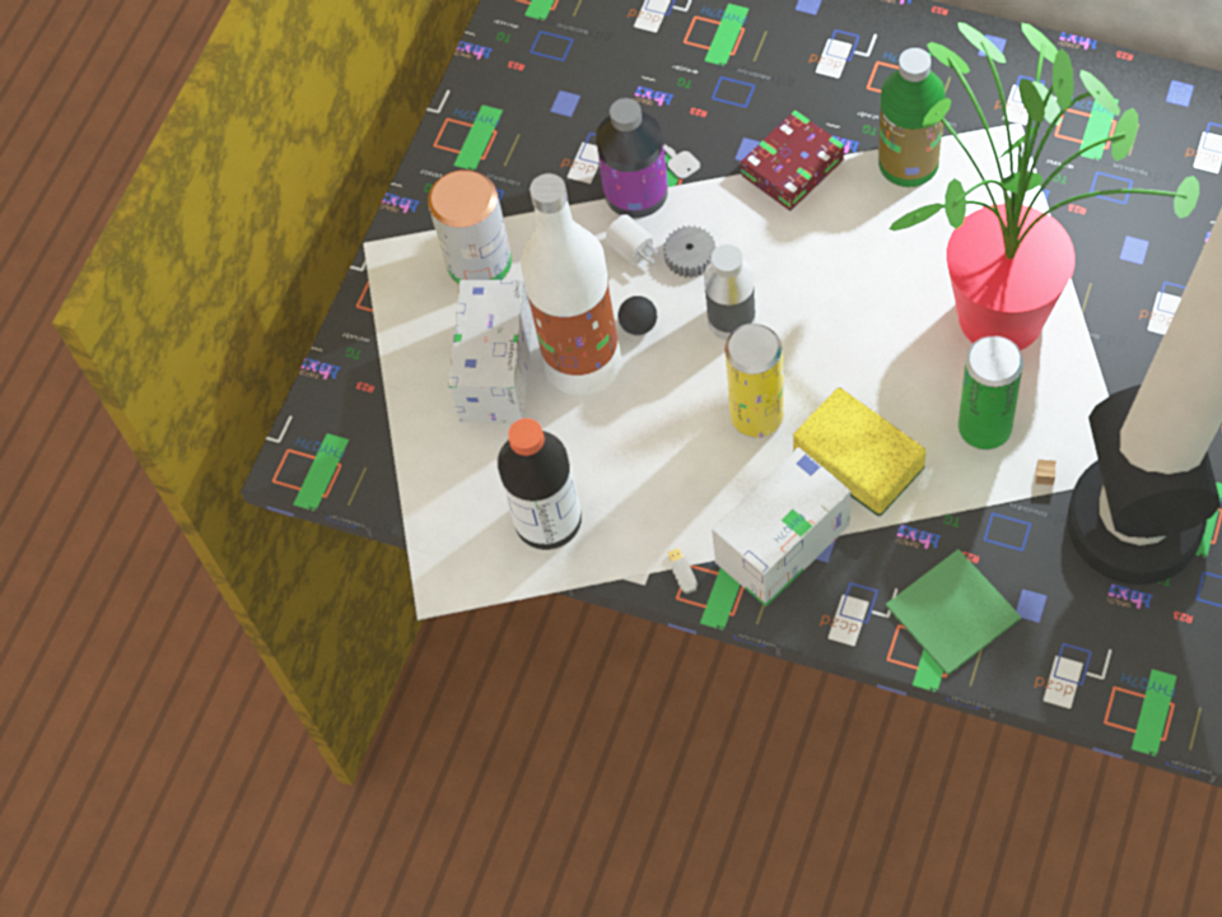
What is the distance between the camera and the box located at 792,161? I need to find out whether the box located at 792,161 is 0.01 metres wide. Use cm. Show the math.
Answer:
Physical span ~ 9.2 cm
Opposite edges: (762, 190), (822, 130)
Span in the image = sqrt((822 - 762)**2 + (190 - 130)**2) = 85 px
Focal length ~ 2140 px
Distance = focal length * physical span / span in the image = 2140 * 9.2 / 85 = 231.6 cm
